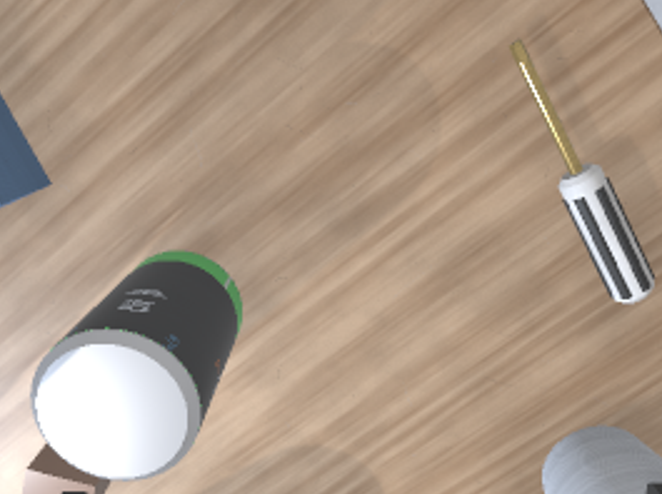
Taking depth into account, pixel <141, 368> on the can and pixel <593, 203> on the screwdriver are 22.4 centimeters apart.
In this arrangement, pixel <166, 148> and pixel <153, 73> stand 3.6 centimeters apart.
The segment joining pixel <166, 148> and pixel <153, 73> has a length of 3.6 centimeters.
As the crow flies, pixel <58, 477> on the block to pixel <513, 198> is 28.4 centimeters.
